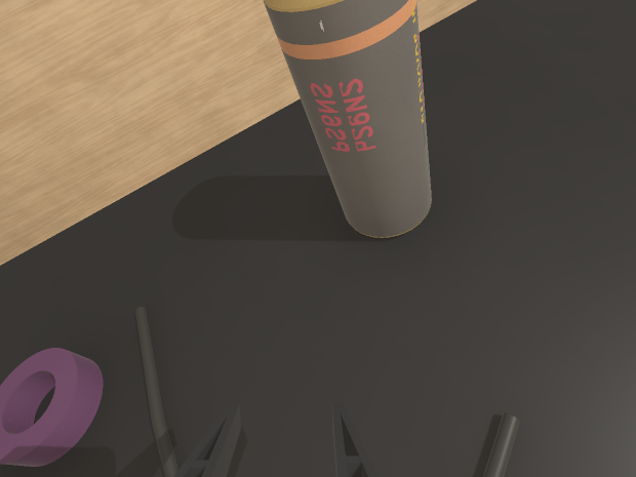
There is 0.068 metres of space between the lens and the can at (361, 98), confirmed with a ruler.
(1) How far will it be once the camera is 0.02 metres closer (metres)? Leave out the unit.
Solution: 0.048
